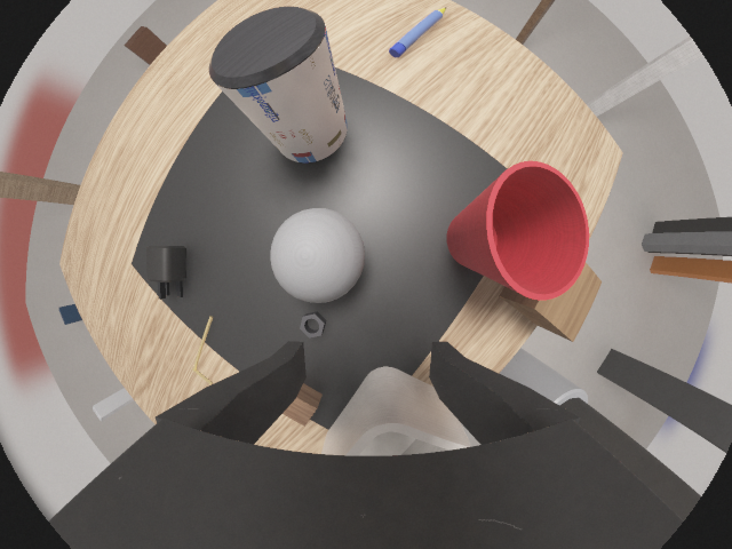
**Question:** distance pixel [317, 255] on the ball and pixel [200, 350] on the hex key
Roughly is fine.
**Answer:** About 19 centimetres.

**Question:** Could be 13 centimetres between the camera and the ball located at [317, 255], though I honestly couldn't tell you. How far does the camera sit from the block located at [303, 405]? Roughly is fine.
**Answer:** About 19 centimetres.

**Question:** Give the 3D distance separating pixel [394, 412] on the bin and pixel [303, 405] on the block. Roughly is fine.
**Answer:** About 9 centimetres.

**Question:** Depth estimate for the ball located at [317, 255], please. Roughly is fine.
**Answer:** About 14 centimetres.

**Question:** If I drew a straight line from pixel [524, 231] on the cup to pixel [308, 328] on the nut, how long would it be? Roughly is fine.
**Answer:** About 19 centimetres.

